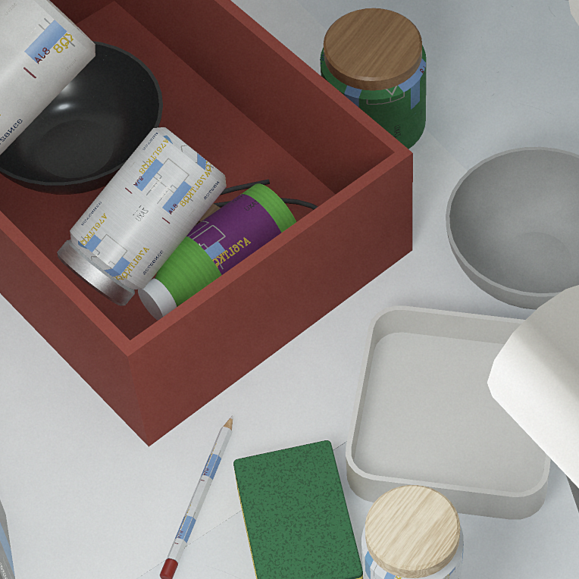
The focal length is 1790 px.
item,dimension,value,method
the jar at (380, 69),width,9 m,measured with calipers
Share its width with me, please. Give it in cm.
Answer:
9 m can't be right. It looks like about 9 cm.
